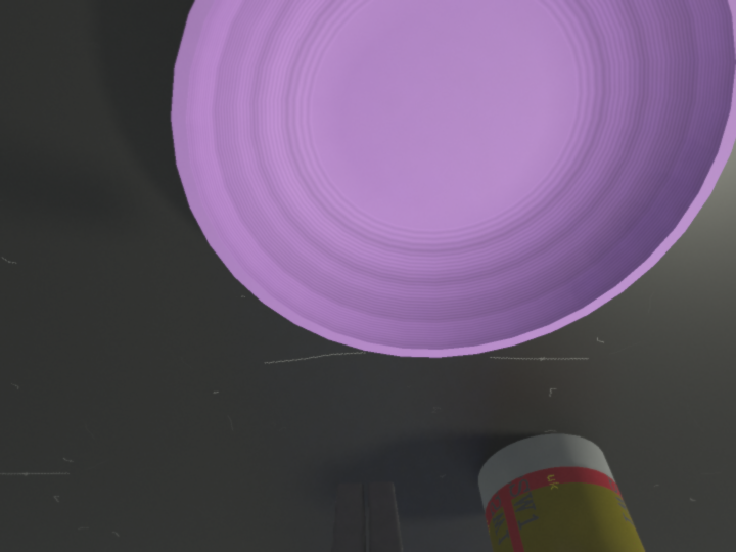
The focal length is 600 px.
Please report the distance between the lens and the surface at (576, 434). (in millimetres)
237 millimeters
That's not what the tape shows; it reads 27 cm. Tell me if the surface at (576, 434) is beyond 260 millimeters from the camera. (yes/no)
yes
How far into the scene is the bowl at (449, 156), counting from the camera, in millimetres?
178 millimeters
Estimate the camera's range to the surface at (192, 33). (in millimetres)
129 millimeters
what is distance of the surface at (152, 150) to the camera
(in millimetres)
177 millimeters
